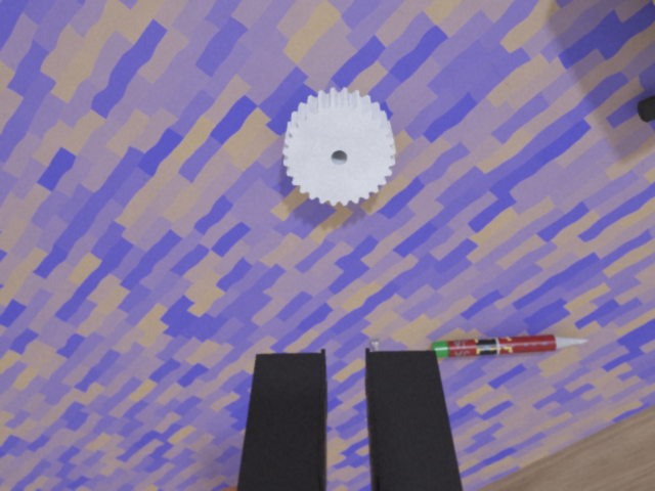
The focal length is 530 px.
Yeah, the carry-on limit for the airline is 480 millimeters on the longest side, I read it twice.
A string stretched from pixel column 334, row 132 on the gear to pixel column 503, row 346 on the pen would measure 187 millimeters.
